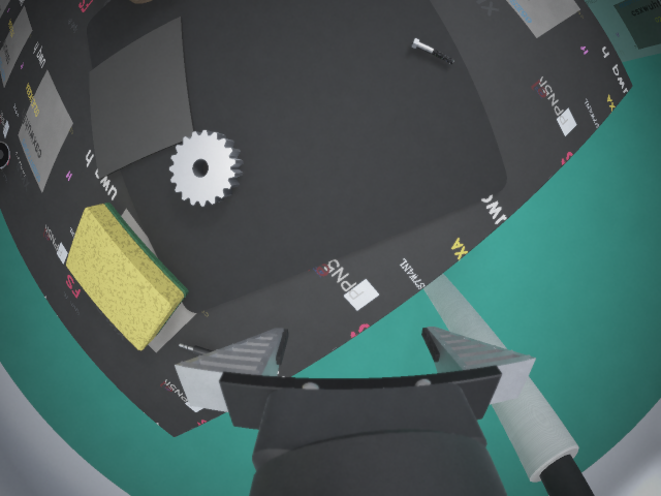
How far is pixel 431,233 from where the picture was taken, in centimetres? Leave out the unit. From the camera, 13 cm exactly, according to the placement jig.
13
